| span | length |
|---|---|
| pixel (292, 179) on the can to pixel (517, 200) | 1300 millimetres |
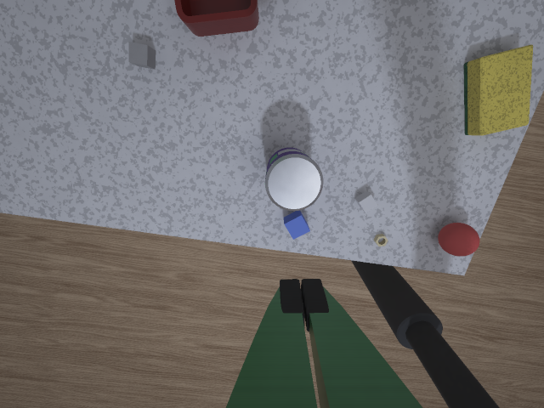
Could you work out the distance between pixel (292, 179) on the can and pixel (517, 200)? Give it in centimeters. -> It comes to 130cm.
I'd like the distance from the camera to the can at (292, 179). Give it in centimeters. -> 23.2cm from the camera.
